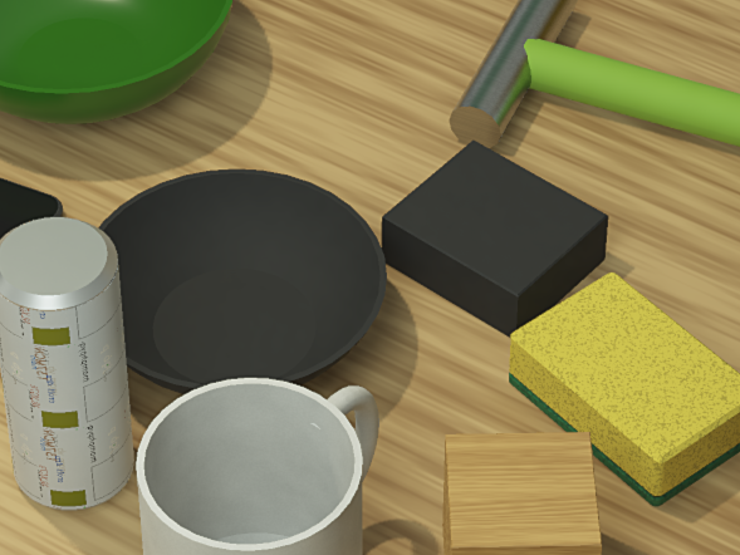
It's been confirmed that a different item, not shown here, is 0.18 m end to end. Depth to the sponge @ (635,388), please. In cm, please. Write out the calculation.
Actual size ≈ 10.3 cm
Edge pixels: (547, 311), (723, 462)
Apparent size = √((723 − 547)² + (462 − 311)²) = 232 px
Focal length ≈ 2950 px
Depth = focal length × actual size ÷ apparent size = 2950 × 10.3 ÷ 232 = 131.0 cm
